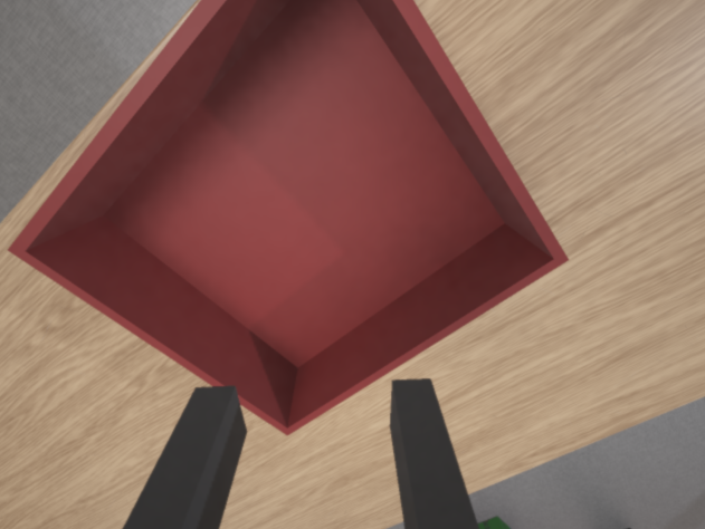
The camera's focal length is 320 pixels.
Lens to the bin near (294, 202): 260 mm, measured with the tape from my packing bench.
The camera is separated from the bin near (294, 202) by 260 mm.
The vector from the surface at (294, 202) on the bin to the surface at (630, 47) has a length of 265 mm.
